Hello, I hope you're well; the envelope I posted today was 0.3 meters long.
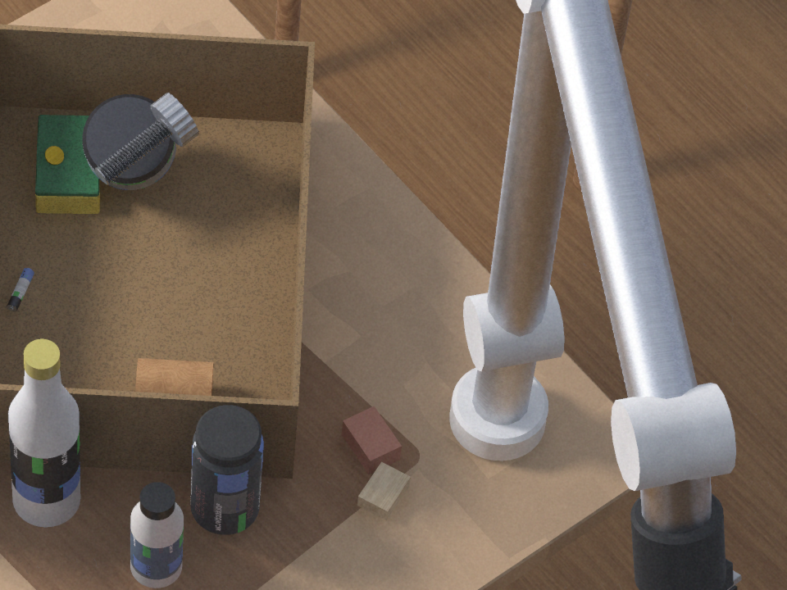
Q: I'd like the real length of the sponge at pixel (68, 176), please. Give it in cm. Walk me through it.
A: Distance ≈ 318.4 cm
Endpoints: (67, 115), (67, 213)
Size in the image = 213 - 115 = 98 px
Focal length ≈ 3410 px
Physical size = distance · size in the image / focal length = 318.4 · 98 / 3410 = 9.2 cm
